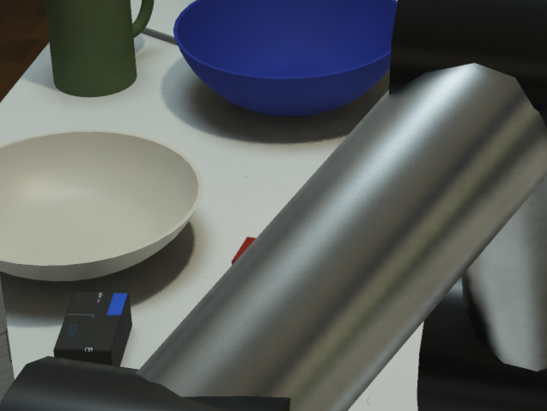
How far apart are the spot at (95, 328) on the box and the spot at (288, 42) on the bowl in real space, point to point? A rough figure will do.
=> The straight-line distance between the spot at (95, 328) on the box and the spot at (288, 42) on the bowl is 43 centimeters.
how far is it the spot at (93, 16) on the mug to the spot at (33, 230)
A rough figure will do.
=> Between the spot at (93, 16) on the mug and the spot at (33, 230), the distance is 22 centimeters.
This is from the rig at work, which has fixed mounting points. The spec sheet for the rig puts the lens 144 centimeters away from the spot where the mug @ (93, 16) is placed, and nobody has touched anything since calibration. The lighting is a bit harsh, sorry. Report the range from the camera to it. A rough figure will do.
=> The distance between the lens and the mug @ (93, 16) is 144 centimeters.
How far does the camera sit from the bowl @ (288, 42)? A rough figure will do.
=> In camera coordinates, the bowl @ (288, 42) has a depth of 151 centimeters.
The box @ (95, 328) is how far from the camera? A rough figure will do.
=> The z-distance from the camera to the box @ (95, 328) is 115 centimeters.
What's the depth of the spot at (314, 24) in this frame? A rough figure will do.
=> The distance between the lens and the spot at (314, 24) is 151 centimeters.
